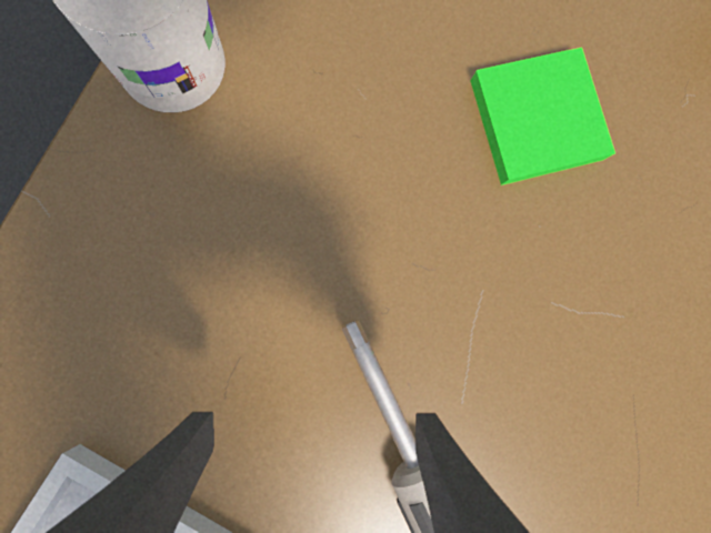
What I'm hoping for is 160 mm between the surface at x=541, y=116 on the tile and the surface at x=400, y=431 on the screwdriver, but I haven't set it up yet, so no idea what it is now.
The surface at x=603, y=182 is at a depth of 237 mm.
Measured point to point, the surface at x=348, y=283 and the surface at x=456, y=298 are 49 mm apart.
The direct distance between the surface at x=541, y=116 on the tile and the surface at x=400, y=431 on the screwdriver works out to 152 mm.
